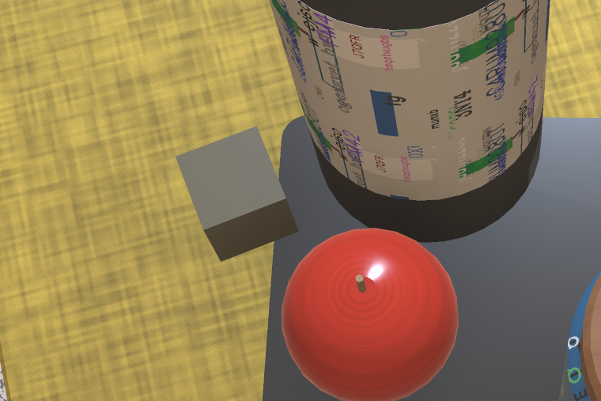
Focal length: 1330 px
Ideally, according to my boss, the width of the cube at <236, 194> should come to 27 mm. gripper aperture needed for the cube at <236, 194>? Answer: roughly 32 mm
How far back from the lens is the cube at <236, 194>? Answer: roughly 480 mm
